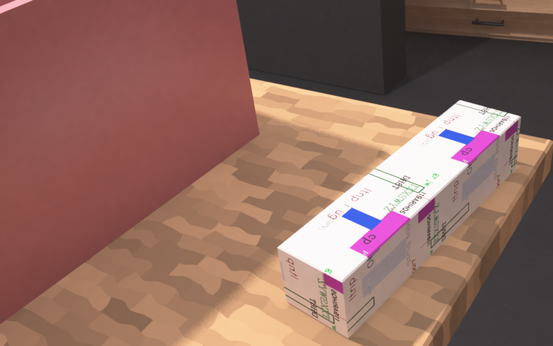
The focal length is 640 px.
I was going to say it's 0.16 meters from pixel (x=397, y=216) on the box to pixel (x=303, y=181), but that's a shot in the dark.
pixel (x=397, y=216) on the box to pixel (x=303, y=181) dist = 0.13 meters
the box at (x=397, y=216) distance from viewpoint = 0.35 meters
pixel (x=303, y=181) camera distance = 0.47 meters
